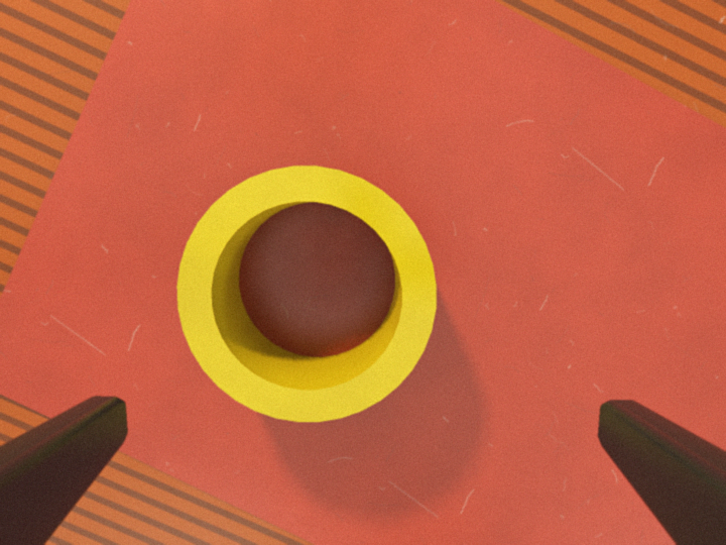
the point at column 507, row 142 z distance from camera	25.6 cm
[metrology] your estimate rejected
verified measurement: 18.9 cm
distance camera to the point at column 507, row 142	18.9 cm
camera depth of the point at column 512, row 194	19.1 cm
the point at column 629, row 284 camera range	19.5 cm
